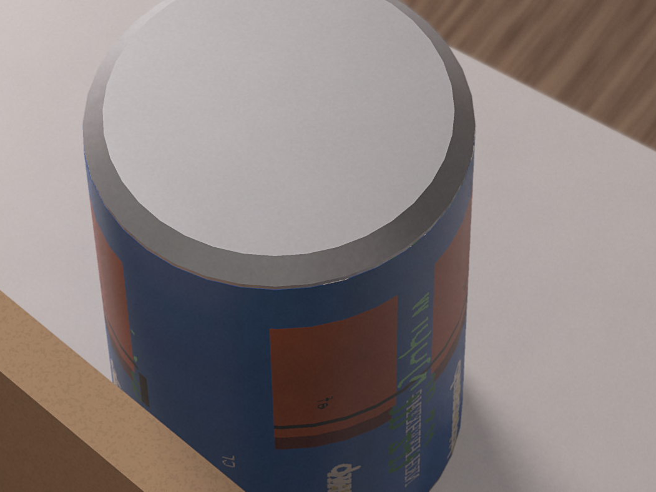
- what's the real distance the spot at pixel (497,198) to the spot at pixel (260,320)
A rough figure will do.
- 6 in
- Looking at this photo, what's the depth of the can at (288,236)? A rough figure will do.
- 23 in
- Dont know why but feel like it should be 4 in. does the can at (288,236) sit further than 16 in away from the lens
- Yes
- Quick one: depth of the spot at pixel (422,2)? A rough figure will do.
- 61 in
